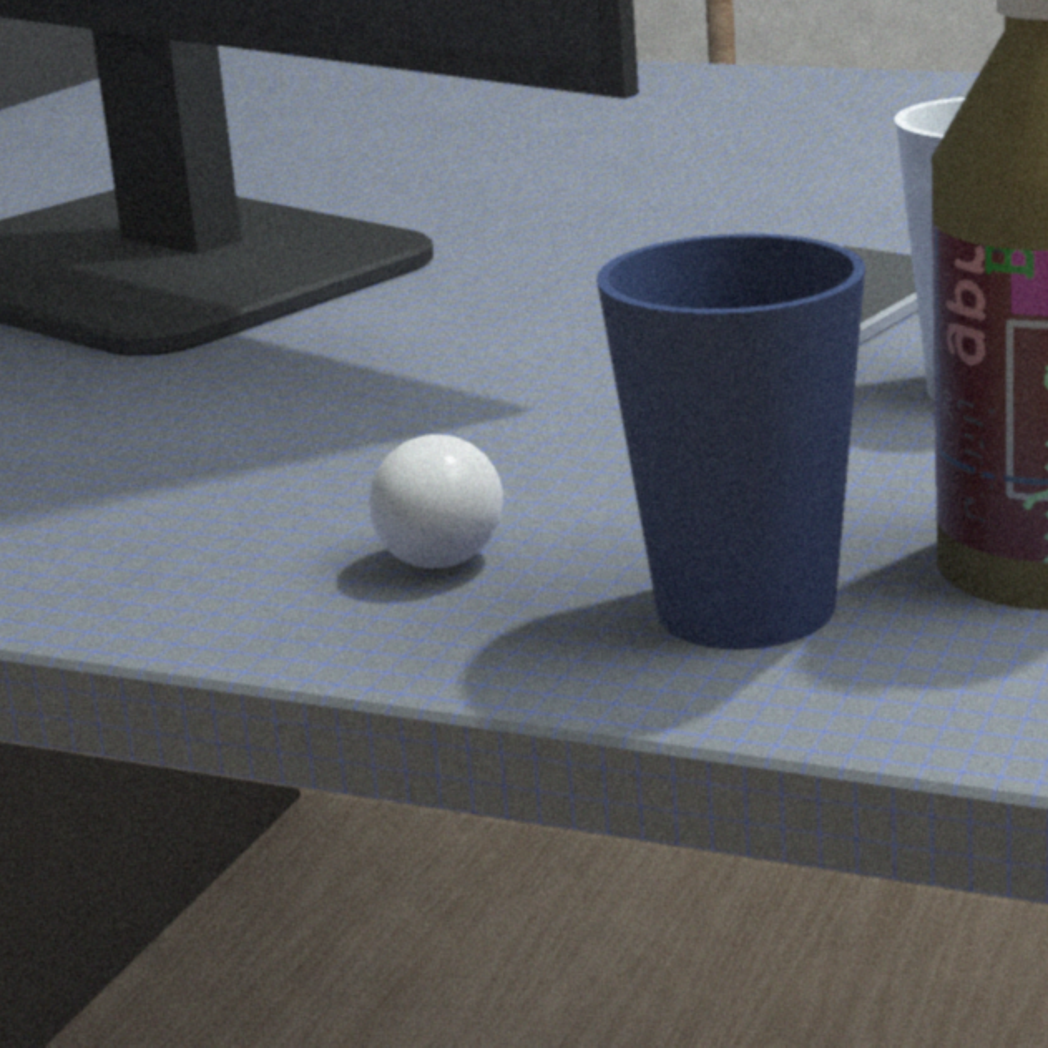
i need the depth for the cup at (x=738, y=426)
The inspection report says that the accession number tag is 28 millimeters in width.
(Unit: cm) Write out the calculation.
Actual size: about 6.0 cm
Endpoints: (626, 441), (849, 441)
Apparent size = 849 - 626 = 223 px
Focal length: about 2030 px
Depth = focal length * actual size / apparent size = 2030 * 6.0 / 223 = 54.6 cm
